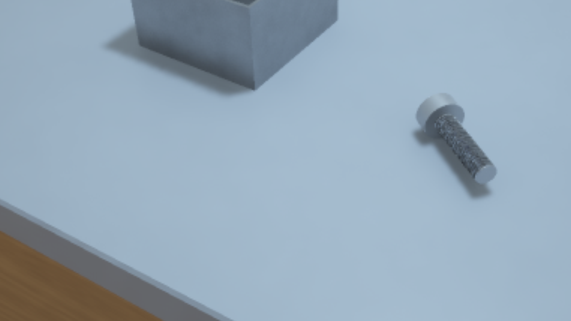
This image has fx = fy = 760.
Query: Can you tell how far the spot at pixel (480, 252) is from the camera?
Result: 36.2 cm
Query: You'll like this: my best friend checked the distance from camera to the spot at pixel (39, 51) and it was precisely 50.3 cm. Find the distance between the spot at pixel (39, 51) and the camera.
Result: 50.3 cm
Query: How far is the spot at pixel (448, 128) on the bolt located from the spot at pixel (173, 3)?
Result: 18 cm
